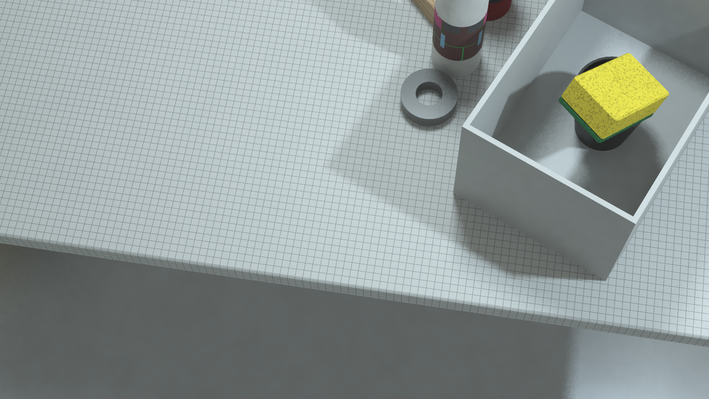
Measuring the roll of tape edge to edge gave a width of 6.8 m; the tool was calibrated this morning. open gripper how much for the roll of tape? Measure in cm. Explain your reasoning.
6.8 m can't be right, so I'll go by the picture.
Depth ≈ 138.4 cm
Opposite edges: (400, 95), (456, 99)
Size in pixels = √((456 − 400)² + (99 − 95)²) = 56 px
Focal length ≈ 1170 px
Real size = depth × size in pixels / focal length = 138.4 × 56 / 1170 = 6.6 cm
